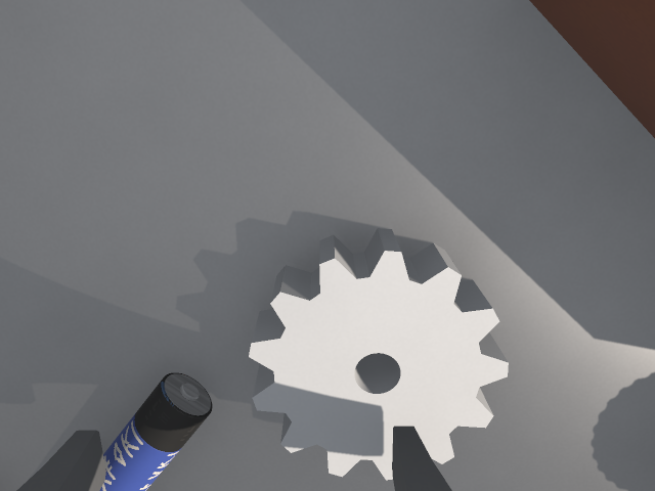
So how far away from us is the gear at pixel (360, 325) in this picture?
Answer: Around 11.9 centimeters.
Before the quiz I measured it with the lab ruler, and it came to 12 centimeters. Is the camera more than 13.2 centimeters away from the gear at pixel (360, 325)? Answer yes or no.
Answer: No.
